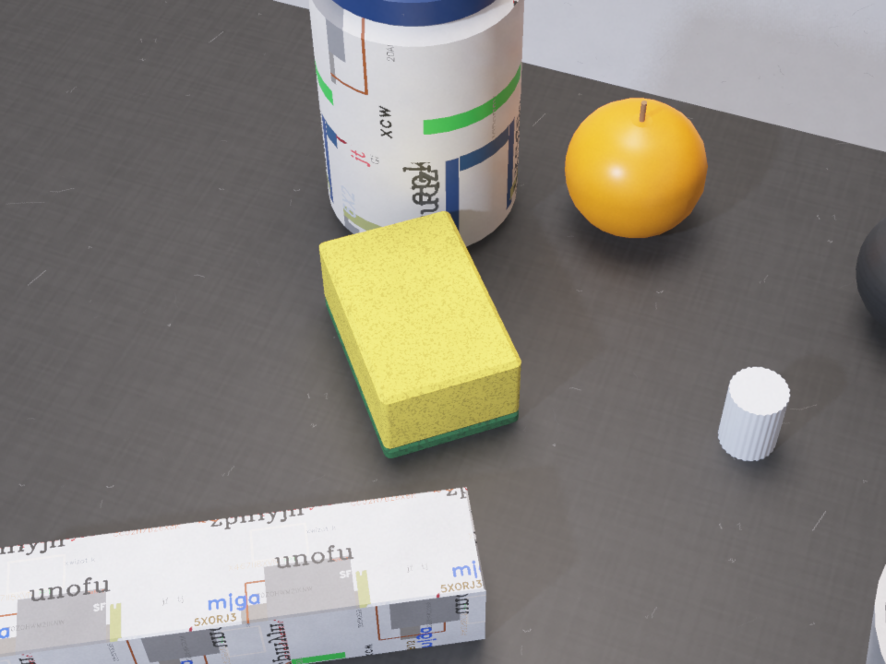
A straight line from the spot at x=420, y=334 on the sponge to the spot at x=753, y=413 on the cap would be 0.132 m long.
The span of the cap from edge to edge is 0.022 m.
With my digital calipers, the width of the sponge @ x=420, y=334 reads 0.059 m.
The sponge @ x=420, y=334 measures 0.059 m across.
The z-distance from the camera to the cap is 0.508 m.
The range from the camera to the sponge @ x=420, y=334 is 0.522 m.
